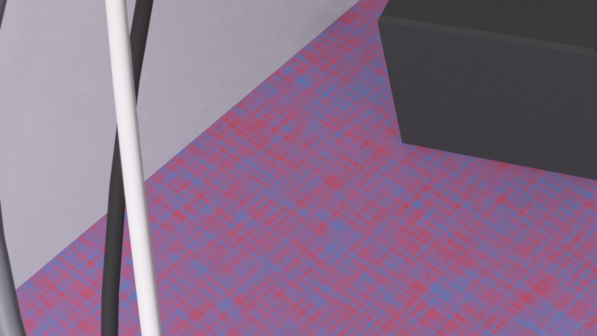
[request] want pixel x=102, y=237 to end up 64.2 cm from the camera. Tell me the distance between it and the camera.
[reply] 65.2 cm
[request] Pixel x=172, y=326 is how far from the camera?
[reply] 61.2 cm
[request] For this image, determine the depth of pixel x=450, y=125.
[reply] 63 cm
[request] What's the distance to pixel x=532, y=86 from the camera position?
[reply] 59.1 cm
